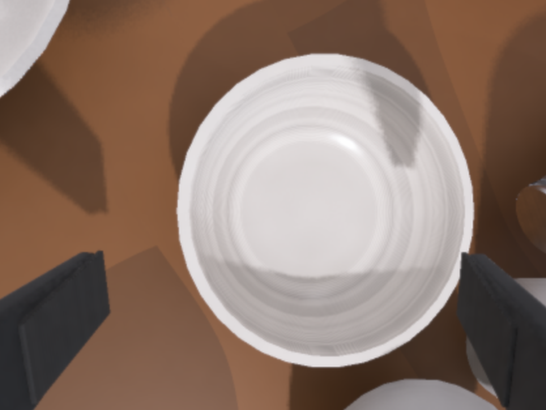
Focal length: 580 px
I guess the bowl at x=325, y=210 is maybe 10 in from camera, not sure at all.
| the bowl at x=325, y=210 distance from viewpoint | 7.4 in. |
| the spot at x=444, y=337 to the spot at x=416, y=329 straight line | 1.6 in. |
